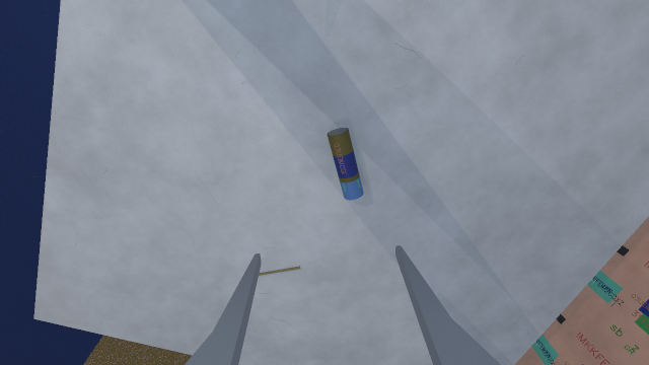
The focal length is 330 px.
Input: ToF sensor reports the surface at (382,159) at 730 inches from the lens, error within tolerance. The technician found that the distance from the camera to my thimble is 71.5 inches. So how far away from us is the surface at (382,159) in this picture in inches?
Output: 730 inches can't be right. It looks like about 13.3 inches.
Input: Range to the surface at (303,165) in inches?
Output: 13.3 inches
